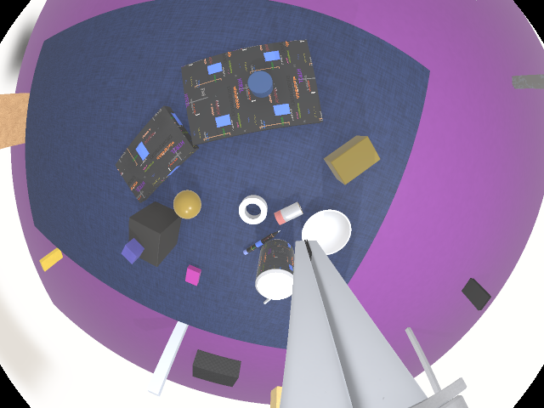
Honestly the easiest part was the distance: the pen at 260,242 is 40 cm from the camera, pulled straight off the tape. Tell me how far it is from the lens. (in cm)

40 cm

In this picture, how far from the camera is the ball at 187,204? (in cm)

33.3 cm

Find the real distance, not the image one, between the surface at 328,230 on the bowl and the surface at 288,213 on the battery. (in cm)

9.9 cm

